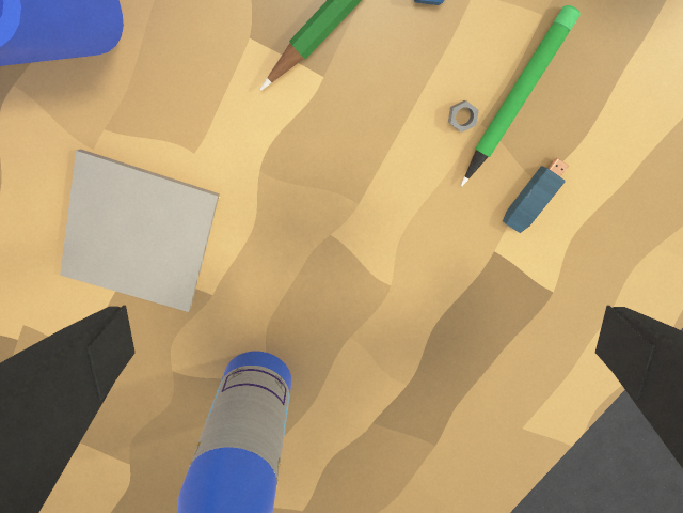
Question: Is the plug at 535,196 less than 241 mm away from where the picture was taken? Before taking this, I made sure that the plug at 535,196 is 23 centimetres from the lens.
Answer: yes

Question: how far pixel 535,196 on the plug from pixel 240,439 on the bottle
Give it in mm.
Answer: Straight line: 180 mm.

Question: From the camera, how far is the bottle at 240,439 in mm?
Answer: That's 208 mm.

